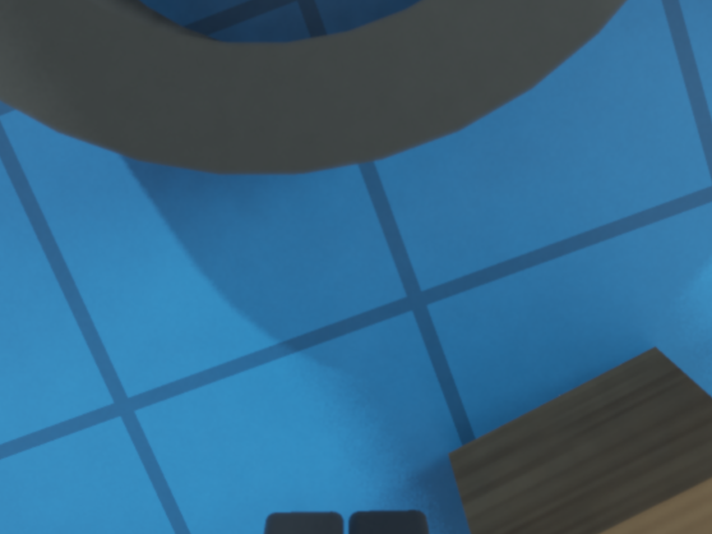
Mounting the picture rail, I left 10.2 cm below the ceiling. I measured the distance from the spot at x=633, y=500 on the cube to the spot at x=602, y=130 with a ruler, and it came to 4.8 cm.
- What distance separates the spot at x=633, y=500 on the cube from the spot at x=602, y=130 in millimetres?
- 48 millimetres
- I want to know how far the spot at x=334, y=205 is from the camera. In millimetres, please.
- 116 millimetres
